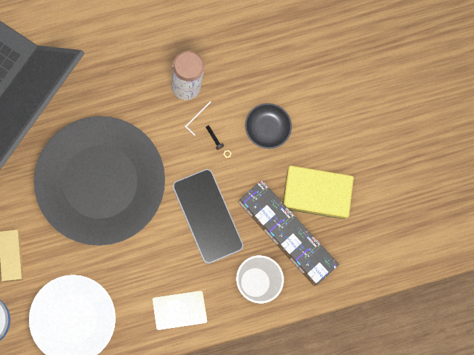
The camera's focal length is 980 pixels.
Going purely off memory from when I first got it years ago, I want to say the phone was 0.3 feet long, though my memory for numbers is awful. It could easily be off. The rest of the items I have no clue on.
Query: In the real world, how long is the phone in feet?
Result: It's 0.5 feet long.
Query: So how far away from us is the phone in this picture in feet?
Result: It's 5.5 feet away.
